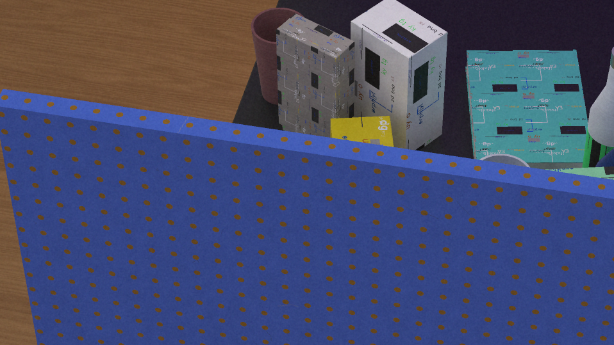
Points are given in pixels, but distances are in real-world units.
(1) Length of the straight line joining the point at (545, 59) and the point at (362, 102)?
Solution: Straight line: 25cm.
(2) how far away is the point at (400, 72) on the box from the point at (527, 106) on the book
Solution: Around 20cm.
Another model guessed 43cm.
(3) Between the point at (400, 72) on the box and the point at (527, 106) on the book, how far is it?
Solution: Estimated: 20cm.
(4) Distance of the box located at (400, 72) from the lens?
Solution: Depth: 208cm.
